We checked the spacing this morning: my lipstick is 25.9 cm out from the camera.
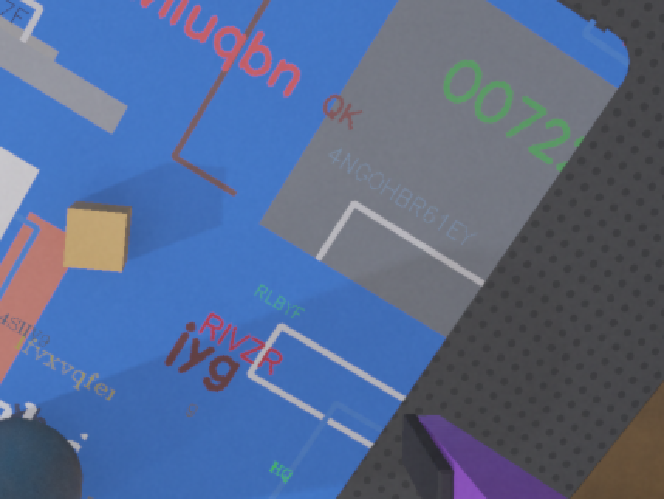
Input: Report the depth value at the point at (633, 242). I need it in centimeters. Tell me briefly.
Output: That's 41 cm.
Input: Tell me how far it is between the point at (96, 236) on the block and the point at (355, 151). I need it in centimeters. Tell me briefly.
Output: Around 12.1 cm, point to point.
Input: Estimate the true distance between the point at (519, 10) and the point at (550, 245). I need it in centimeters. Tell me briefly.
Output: ~10.5 cm
